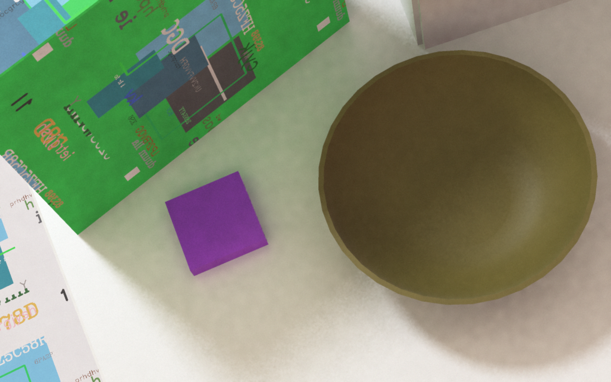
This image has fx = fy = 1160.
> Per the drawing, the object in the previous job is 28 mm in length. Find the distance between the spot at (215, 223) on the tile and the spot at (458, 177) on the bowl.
about 144 mm
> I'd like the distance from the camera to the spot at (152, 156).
about 690 mm
